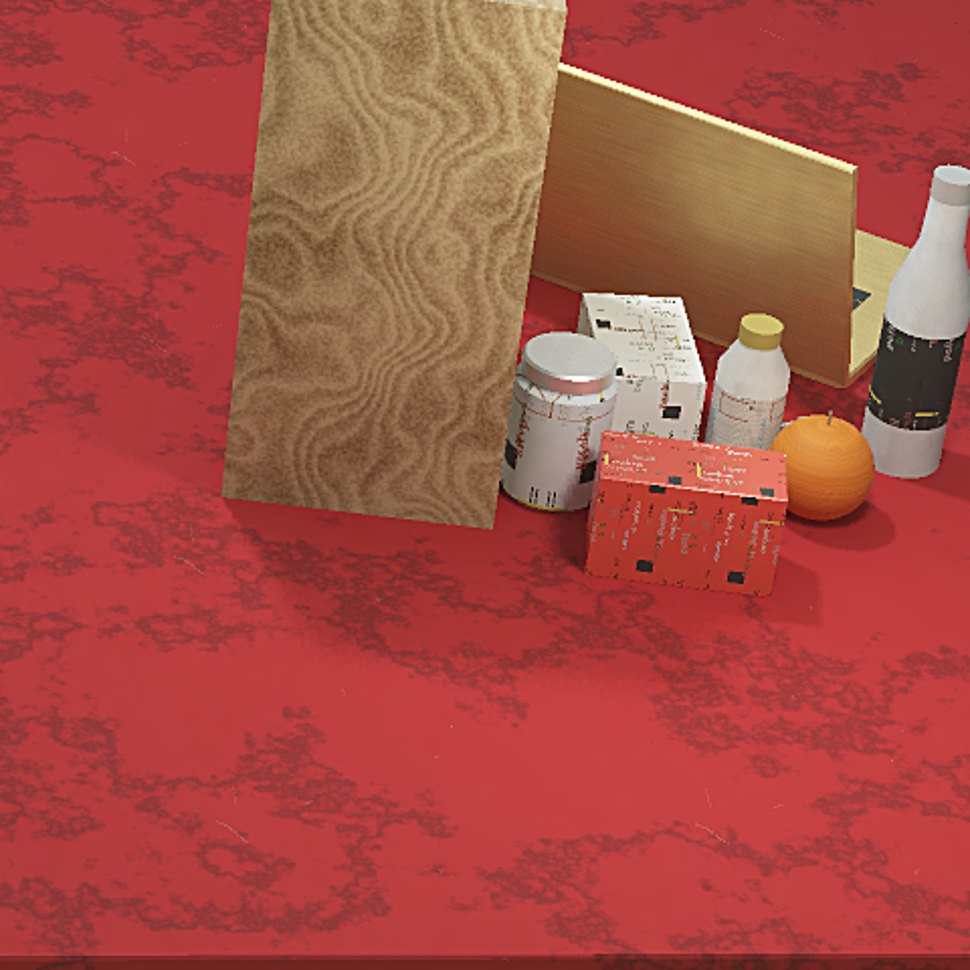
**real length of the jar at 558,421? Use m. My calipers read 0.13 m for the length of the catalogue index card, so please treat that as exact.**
Approximately 0.12 m

